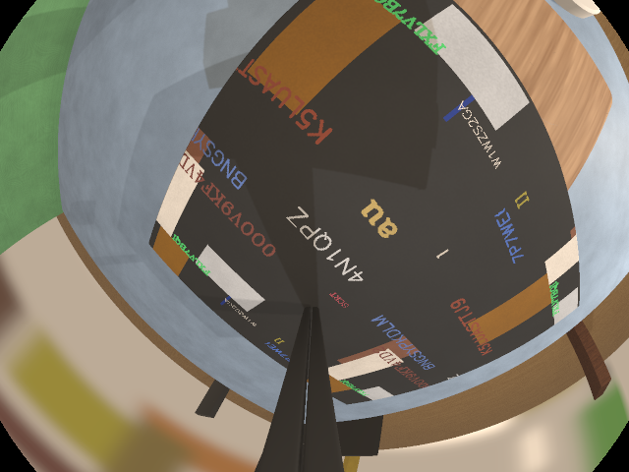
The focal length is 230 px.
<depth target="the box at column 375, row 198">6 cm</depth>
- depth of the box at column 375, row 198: 6 cm
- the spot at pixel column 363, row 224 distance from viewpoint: 6 cm
